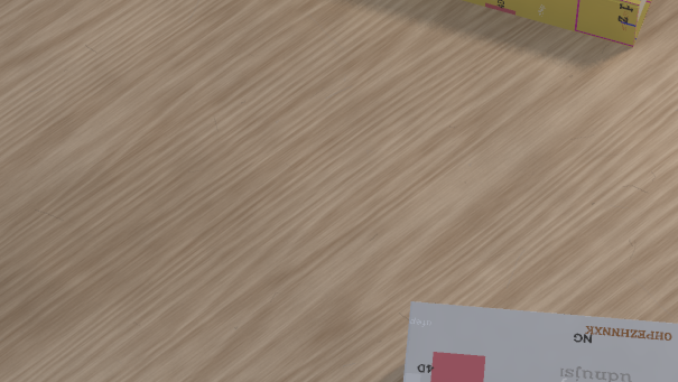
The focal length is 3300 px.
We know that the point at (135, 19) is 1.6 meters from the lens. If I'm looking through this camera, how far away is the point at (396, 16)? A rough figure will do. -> 1.6 meters.
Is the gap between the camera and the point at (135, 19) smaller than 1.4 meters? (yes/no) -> No.
